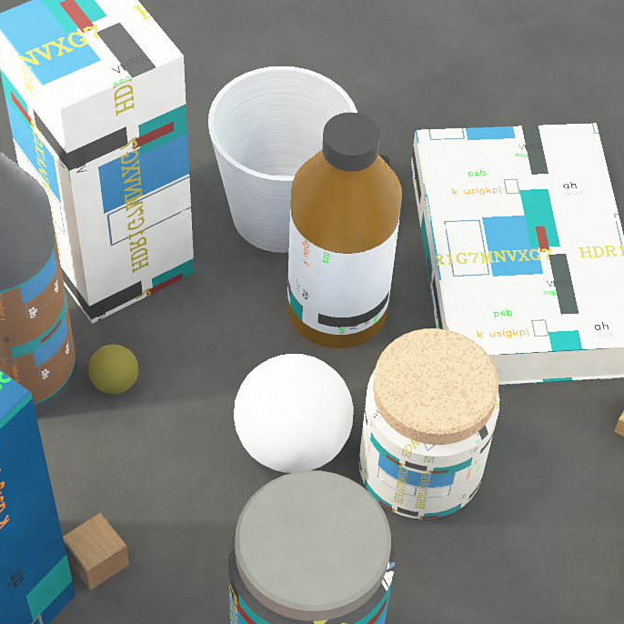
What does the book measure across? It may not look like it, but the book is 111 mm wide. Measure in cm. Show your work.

True size = 11.1 cm, as given
So the width is 11.1 cm.
